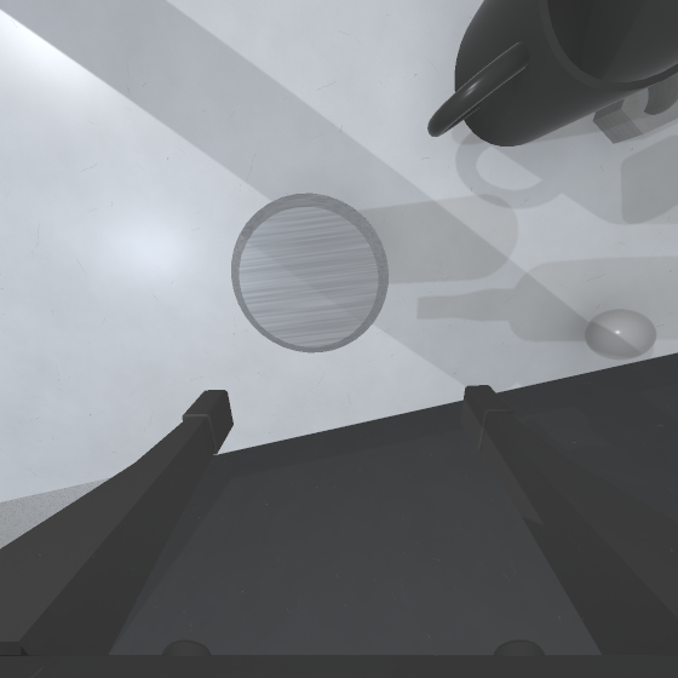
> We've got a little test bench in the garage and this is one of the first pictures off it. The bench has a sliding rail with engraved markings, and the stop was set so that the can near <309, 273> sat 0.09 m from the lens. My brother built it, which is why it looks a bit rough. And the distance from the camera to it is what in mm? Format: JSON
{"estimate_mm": 90}
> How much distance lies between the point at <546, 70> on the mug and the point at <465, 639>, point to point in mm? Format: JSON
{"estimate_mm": 529}
